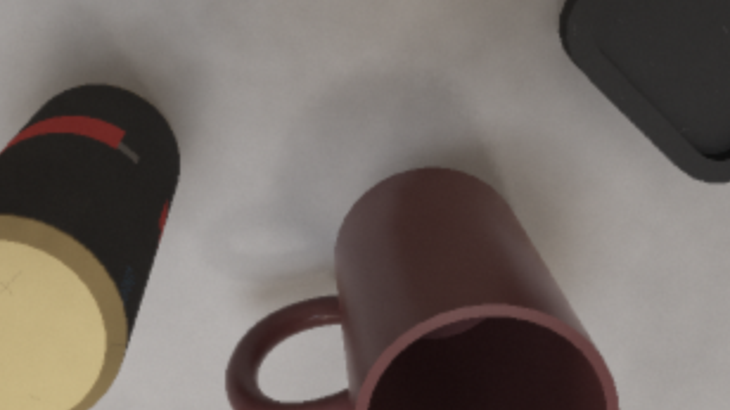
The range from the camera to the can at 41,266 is 8.4 inches.
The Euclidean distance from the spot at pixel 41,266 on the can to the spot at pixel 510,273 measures 4.7 inches.
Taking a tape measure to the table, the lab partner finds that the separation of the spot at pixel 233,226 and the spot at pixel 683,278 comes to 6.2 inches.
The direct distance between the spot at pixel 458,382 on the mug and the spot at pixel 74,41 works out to 6.6 inches.
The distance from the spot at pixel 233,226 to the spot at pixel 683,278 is 6.2 inches.
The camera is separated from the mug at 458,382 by 13.5 inches.
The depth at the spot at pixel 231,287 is 14.4 inches.
